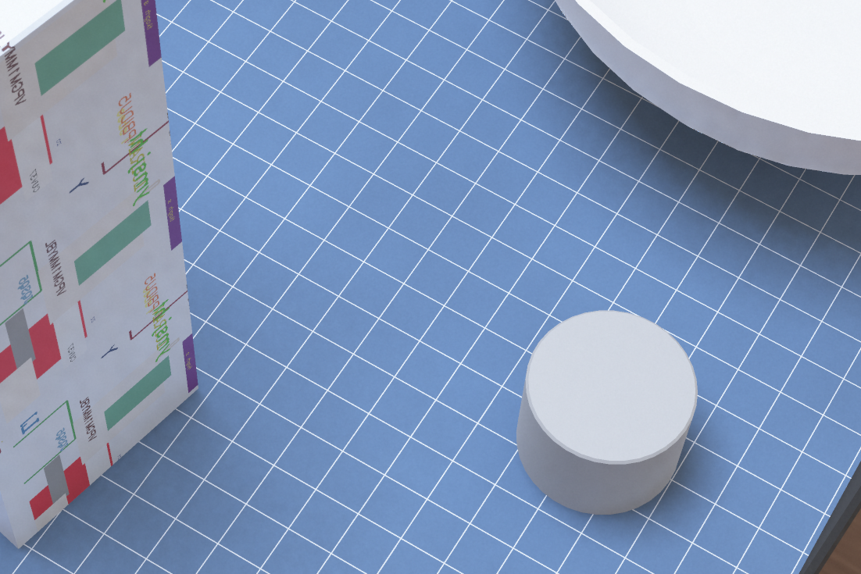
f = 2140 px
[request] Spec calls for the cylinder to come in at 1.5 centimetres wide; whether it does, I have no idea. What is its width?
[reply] 4 centimetres
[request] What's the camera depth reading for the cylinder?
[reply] 50.9 centimetres
